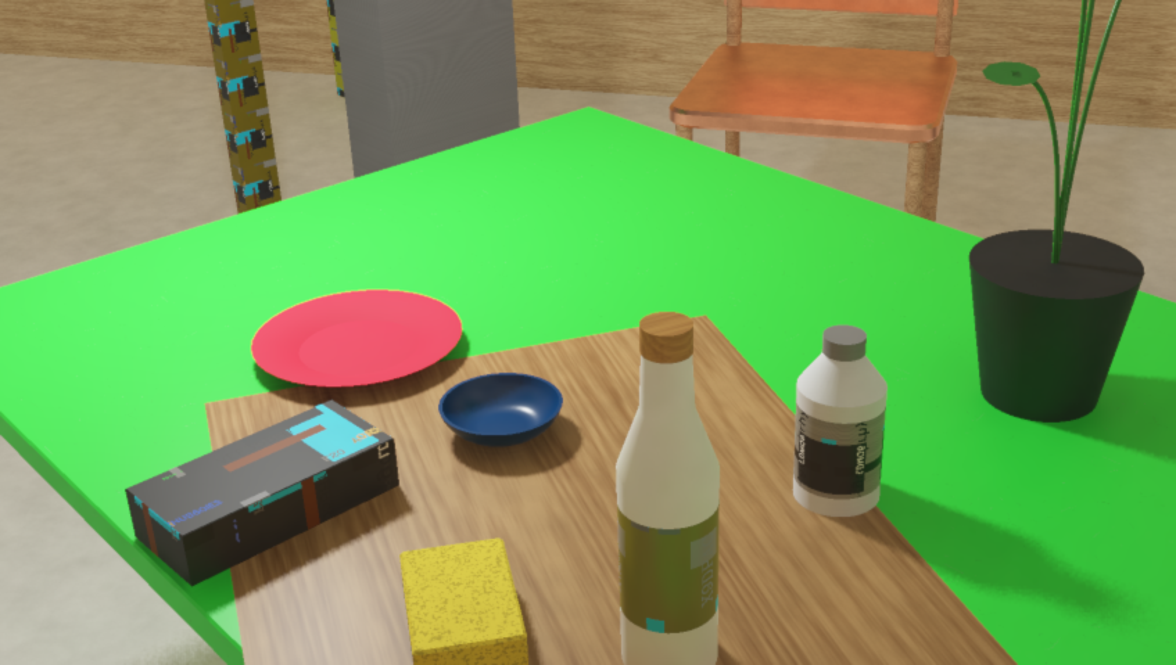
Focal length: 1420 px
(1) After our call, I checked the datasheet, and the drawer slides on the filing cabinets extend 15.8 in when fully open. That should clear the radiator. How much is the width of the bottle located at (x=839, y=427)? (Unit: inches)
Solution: Approx. 2.4 in.
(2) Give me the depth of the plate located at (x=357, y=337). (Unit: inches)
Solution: Approx. 50.3 in.
